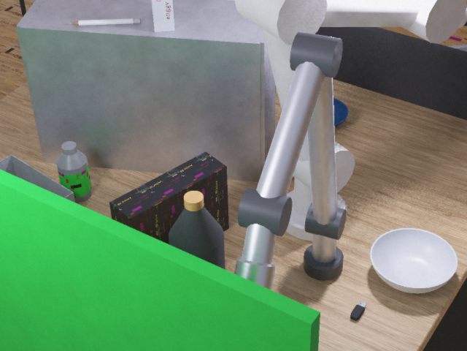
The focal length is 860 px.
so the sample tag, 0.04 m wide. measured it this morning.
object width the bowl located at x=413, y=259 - 0.15 m
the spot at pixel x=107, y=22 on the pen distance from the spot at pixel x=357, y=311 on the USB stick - 0.73 m
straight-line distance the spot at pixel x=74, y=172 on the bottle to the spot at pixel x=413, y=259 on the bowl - 0.69 m
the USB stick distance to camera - 1.53 m
